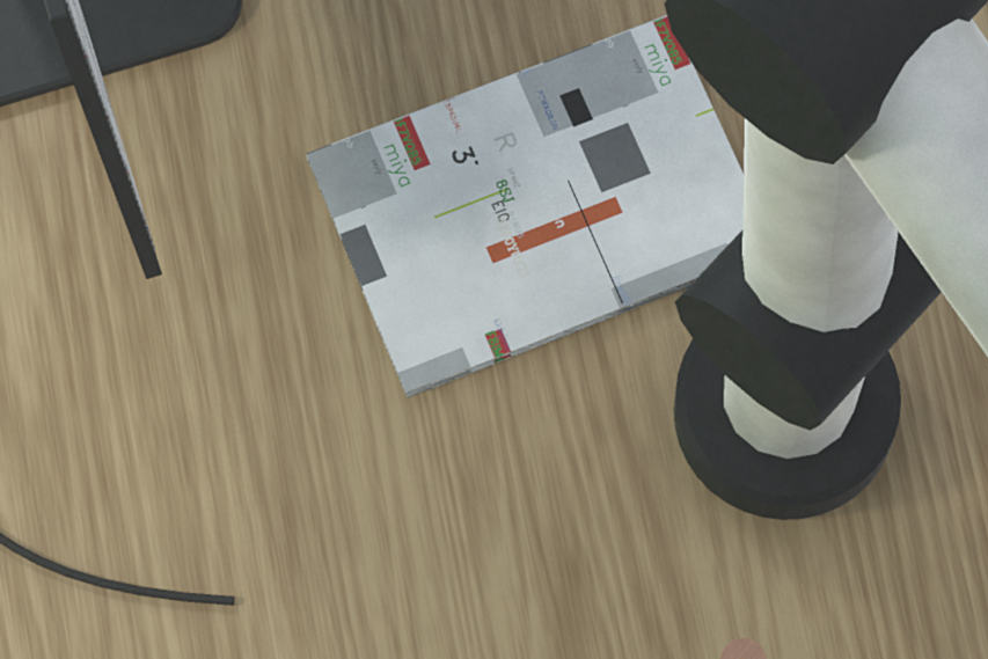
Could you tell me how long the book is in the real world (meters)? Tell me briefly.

The span of the book along its longest direction is 0.2 m.

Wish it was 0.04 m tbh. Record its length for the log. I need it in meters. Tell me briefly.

The true length of the book, not its pixel size, is 0.2 m.

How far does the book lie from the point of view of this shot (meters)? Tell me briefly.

Along the camera's viewing axis, the book is 1.64 m out.

